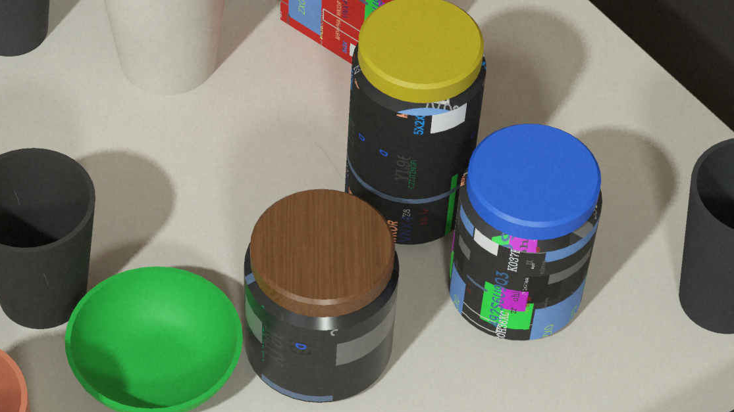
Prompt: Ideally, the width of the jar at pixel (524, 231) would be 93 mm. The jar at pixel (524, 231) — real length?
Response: roughly 124 mm

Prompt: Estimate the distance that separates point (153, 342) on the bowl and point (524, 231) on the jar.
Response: roughly 220 mm

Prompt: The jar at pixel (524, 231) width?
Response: roughly 74 mm

